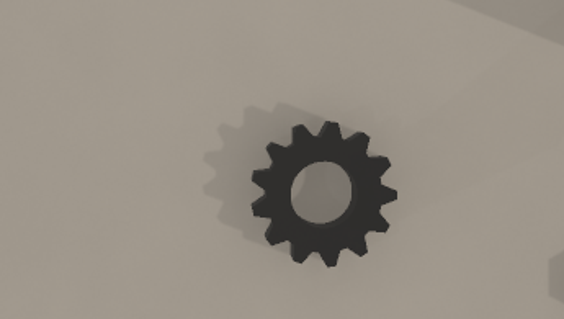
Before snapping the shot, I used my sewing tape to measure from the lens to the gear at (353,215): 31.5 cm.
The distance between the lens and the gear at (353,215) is 31.5 cm.
